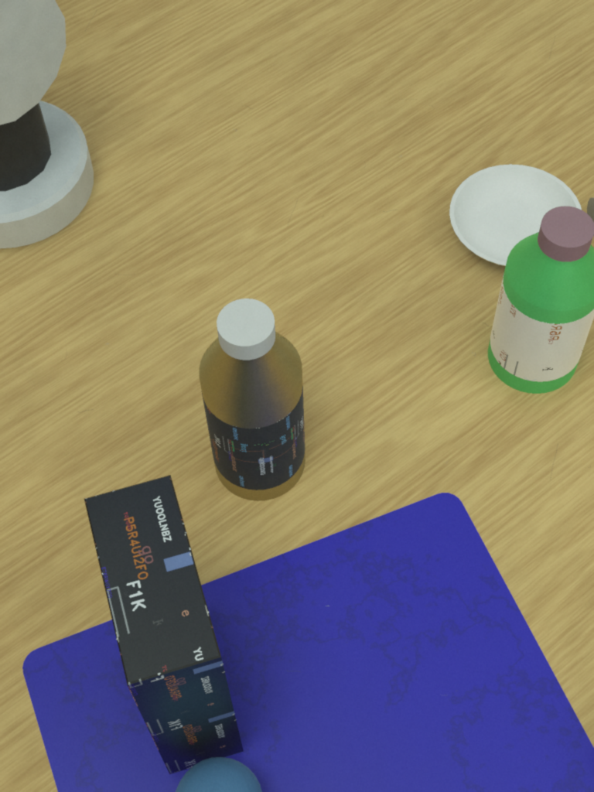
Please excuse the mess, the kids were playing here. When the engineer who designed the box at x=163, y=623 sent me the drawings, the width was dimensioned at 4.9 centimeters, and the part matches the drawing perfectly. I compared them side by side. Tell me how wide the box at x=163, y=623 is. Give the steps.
Physical size: about 4.9 cm (given)
There's nothing to calculate: the width is 4.9 cm.
